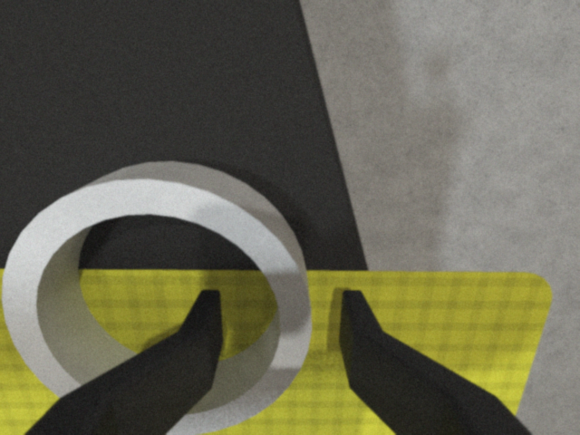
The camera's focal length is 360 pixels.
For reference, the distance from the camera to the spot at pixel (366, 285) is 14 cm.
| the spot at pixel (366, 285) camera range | 14 cm. |
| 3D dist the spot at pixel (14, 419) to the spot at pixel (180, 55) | 18 cm. |
